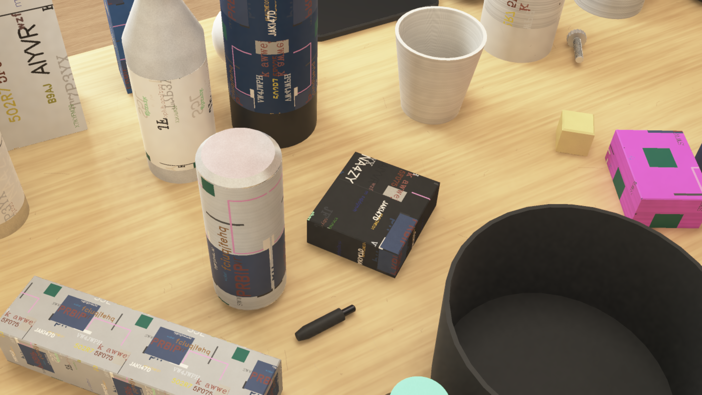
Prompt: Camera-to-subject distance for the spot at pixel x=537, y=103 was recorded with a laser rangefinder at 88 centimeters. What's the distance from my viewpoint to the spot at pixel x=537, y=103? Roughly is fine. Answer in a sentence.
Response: The depth is 88 centimeters.

